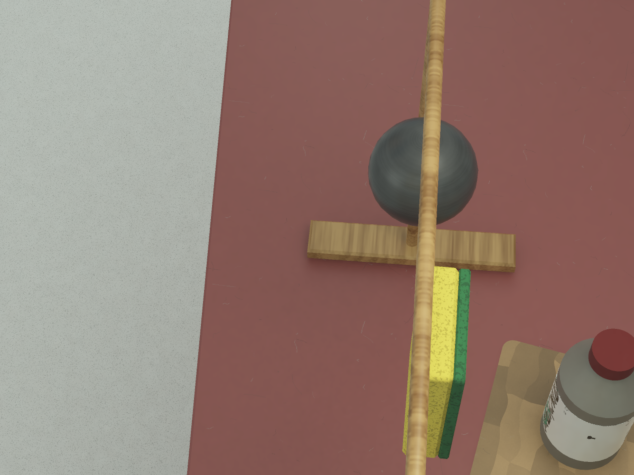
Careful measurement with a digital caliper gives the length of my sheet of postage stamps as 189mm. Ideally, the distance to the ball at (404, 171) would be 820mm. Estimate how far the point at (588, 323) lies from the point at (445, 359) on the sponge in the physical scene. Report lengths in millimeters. 343
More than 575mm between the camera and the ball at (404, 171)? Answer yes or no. yes
